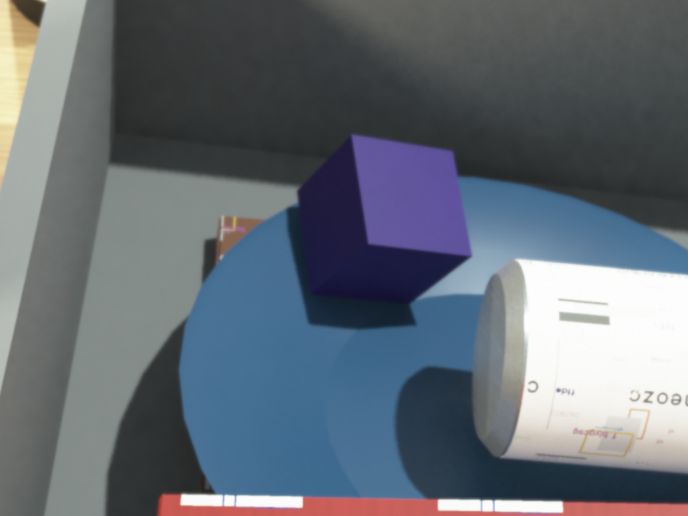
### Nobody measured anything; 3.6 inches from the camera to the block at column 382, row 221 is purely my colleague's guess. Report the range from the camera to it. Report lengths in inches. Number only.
14.9

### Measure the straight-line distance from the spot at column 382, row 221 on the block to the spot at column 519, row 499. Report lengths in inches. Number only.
3.4

